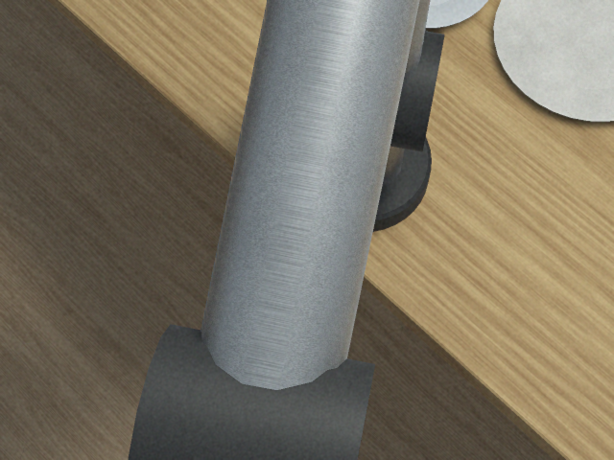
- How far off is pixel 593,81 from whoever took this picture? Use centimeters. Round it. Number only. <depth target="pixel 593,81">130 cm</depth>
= 130
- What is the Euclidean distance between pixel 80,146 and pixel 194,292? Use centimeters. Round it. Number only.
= 31
